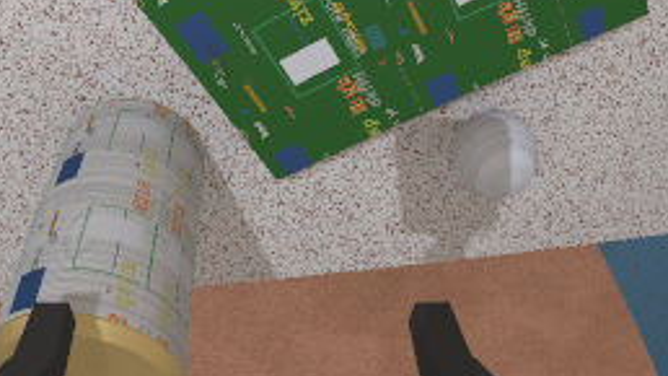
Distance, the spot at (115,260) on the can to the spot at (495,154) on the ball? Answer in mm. It comes to 155 millimetres.
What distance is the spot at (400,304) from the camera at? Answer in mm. The depth is 706 millimetres.
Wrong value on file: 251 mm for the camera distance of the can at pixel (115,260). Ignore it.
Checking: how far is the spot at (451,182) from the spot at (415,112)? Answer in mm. It comes to 64 millimetres.
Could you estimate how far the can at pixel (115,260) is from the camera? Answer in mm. The camera is 160 millimetres from the can at pixel (115,260).
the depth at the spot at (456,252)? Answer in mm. The depth is 319 millimetres.
